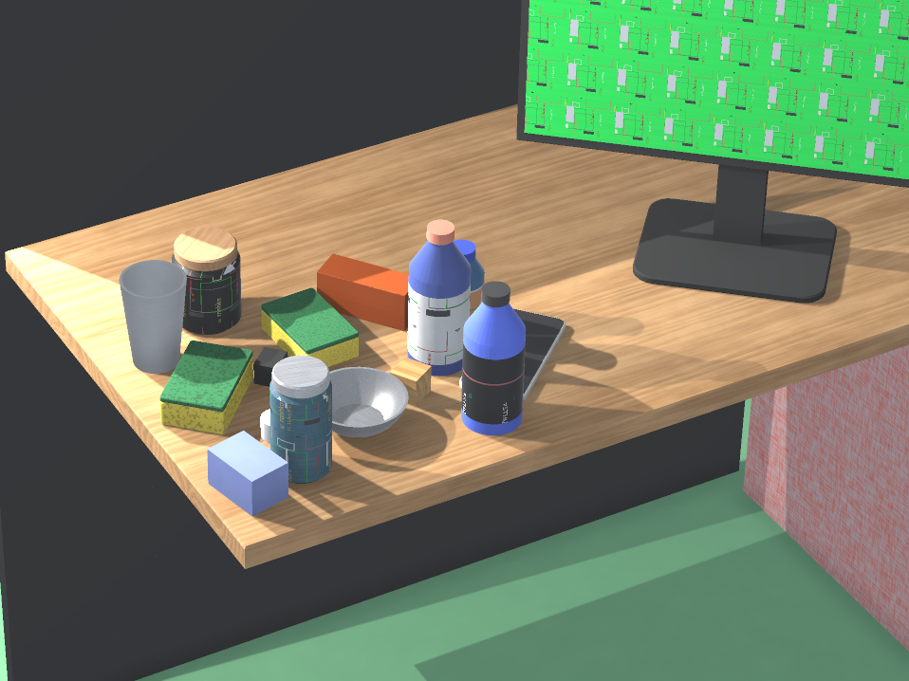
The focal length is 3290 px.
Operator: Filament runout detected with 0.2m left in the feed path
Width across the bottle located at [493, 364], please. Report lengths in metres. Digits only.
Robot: 0.06
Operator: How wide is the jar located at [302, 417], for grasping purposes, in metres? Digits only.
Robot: 0.06
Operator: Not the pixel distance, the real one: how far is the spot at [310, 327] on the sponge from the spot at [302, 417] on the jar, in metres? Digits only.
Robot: 0.25
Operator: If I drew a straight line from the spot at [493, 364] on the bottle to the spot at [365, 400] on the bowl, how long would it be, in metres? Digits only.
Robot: 0.17
